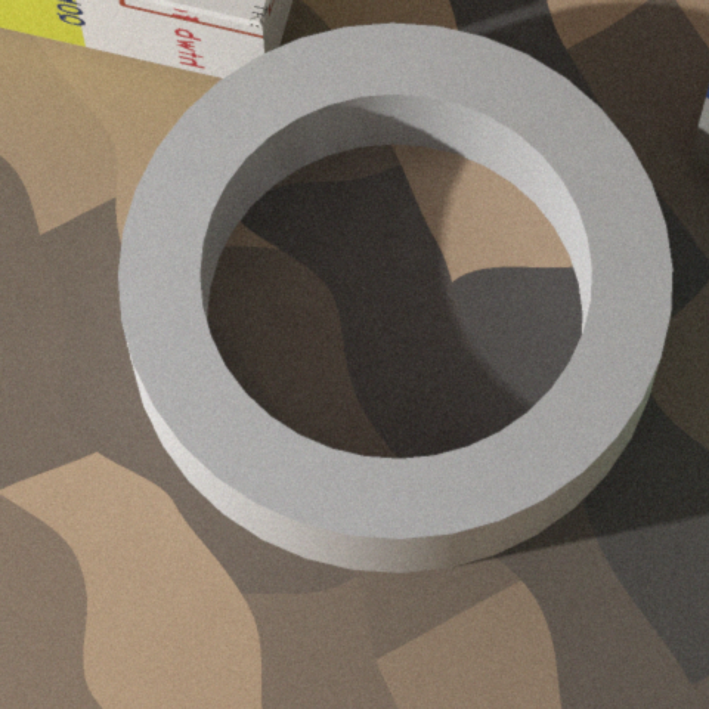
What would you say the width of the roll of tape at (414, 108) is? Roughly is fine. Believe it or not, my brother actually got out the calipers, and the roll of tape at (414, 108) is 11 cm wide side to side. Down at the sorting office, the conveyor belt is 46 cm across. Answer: 11 cm.
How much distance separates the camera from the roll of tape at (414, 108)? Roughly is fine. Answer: Approx. 56 cm.
